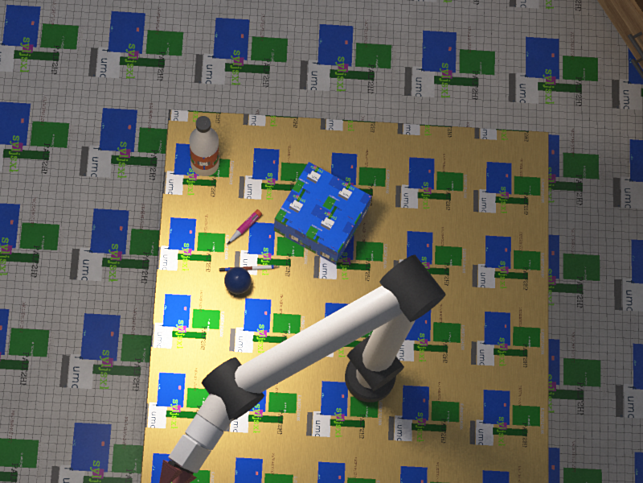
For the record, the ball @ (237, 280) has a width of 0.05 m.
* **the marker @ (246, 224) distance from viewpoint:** 3.18 m
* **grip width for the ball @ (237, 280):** 0.05 m
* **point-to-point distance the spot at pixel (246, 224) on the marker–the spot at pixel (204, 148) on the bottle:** 0.18 m
